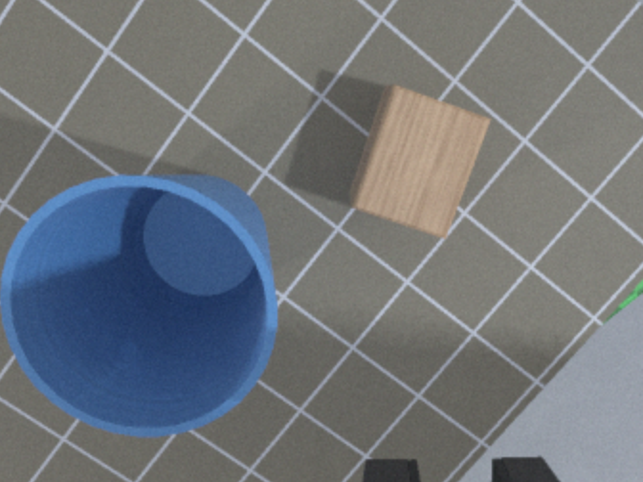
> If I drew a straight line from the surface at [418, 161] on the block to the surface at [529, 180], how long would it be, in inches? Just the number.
2.8
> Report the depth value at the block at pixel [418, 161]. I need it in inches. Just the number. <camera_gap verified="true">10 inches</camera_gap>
10
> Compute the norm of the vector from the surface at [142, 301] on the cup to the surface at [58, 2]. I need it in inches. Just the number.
4.7
